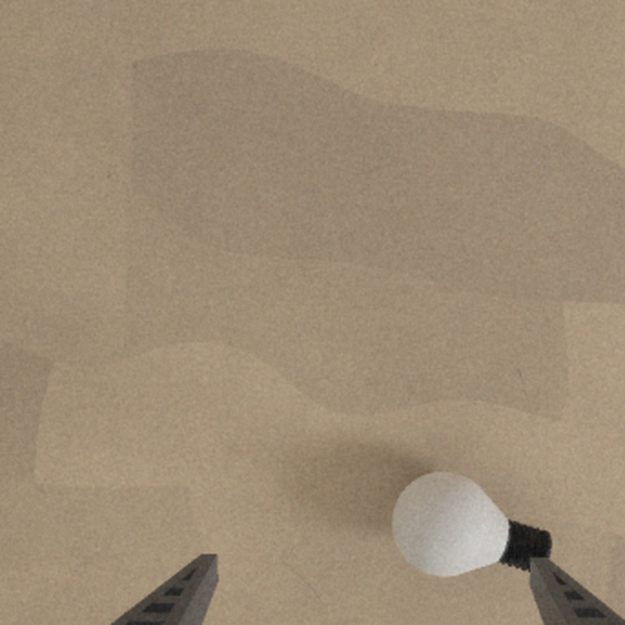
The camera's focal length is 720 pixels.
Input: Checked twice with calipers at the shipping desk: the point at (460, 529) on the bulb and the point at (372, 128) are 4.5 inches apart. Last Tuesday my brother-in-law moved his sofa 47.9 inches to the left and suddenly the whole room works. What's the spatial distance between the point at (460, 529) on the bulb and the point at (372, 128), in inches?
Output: 4.5
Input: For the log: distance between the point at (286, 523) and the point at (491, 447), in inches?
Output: 2.7
